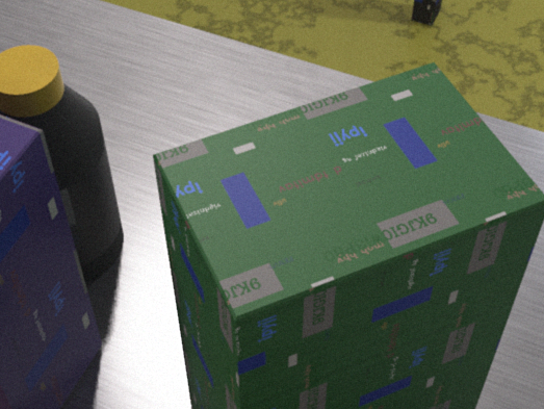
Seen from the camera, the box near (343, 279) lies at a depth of 10 inches.
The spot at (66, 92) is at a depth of 16 inches.
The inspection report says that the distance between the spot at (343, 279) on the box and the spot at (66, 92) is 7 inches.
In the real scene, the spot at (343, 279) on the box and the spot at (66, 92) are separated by 7 inches, point to point.
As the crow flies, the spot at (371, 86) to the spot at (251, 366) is 4 inches.
